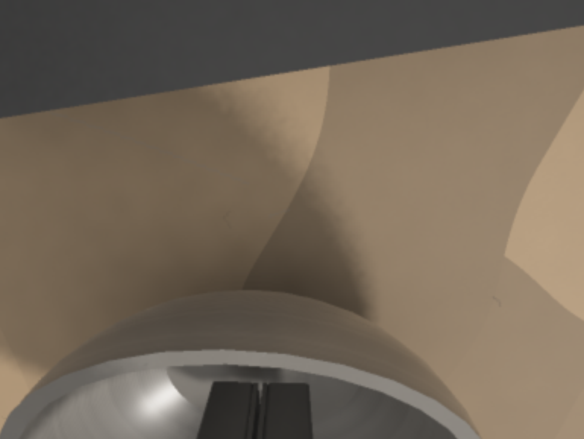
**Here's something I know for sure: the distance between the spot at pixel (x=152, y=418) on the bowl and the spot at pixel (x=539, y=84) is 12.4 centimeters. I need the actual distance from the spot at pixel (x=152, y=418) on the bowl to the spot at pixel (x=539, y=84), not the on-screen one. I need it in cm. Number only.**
12.4

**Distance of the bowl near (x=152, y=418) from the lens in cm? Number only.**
12.9

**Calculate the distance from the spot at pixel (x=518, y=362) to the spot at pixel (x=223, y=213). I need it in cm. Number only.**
9.1

